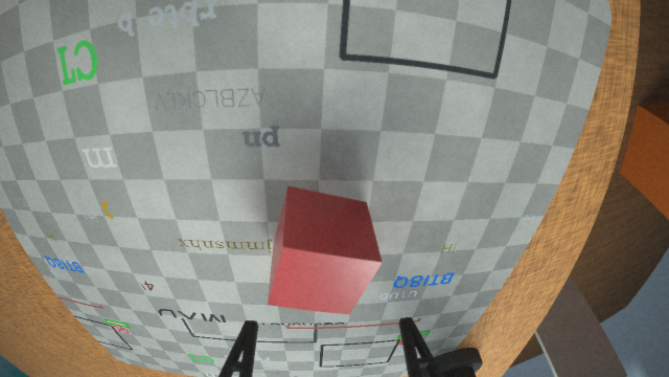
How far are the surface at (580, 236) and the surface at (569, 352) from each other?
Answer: Close to 159.5cm.
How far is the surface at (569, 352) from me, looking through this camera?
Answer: 109.5cm, roughly.
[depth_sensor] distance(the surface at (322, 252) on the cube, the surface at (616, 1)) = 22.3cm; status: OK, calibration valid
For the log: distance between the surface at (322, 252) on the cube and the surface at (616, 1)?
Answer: I get 22.3cm.
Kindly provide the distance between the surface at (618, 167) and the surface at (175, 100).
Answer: 236.8cm
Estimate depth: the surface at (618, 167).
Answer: The depth is 139.1cm.
